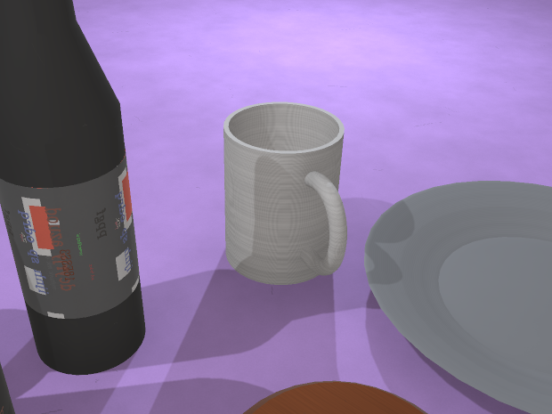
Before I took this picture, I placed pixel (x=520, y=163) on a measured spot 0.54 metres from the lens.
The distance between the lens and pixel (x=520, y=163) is 0.54 metres.
